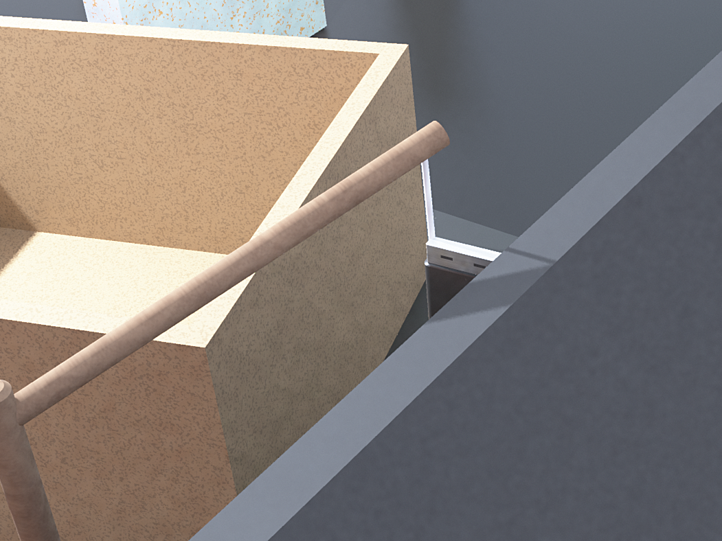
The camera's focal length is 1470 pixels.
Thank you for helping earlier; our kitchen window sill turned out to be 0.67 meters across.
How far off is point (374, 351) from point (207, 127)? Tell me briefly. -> It's about 0.193 meters.
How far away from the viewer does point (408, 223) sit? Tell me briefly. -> 0.936 meters, roughly.
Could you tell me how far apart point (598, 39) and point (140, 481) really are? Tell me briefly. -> Close to 2.128 meters.
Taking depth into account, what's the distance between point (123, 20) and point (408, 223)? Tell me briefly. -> I get 1.618 meters.
